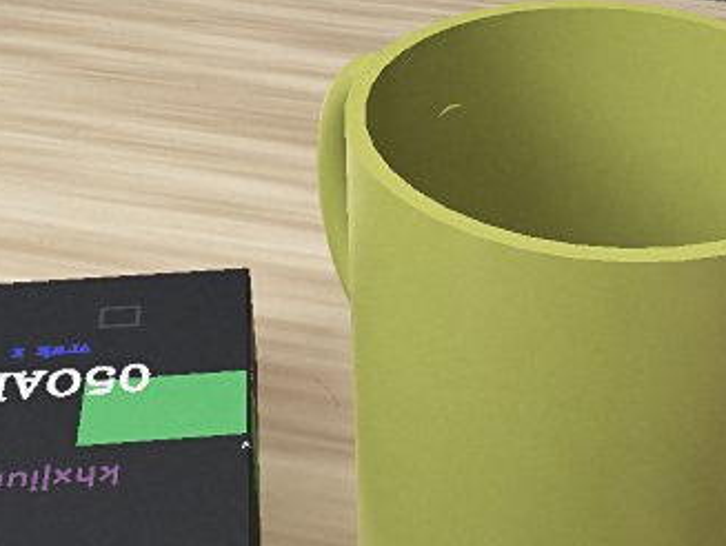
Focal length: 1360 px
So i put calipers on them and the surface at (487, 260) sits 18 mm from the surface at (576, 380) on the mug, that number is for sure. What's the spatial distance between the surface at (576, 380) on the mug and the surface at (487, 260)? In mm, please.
18 mm.
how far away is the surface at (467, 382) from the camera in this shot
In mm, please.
163 mm.
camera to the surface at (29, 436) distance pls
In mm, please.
216 mm.
